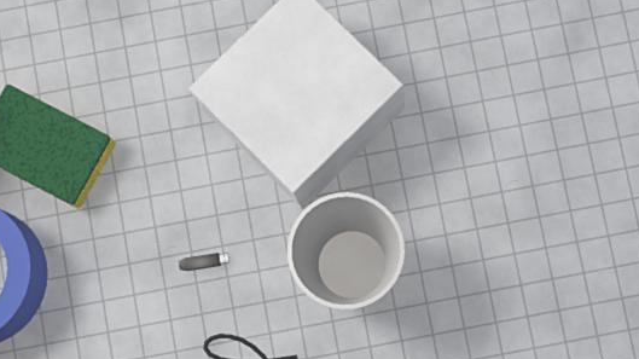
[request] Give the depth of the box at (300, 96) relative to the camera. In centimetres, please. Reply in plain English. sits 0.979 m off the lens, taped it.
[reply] It's 97.9cm, as stated.
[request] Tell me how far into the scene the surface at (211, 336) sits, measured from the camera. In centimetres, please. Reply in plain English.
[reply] The depth is 103.2cm.
